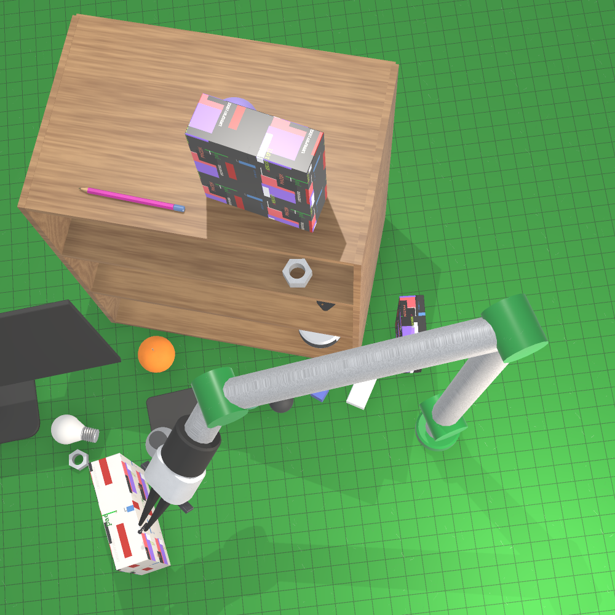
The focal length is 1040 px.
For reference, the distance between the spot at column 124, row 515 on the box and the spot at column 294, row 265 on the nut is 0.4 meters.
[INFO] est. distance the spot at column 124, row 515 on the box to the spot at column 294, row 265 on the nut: 0.4 meters
